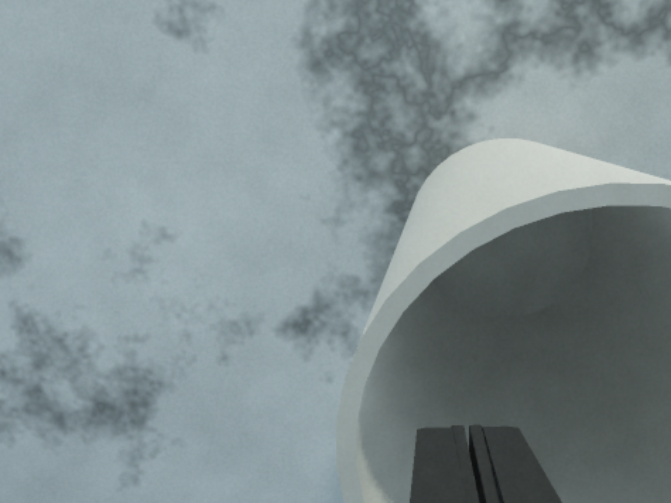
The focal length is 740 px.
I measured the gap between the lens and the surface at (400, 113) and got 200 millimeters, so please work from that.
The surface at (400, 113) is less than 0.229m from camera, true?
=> yes
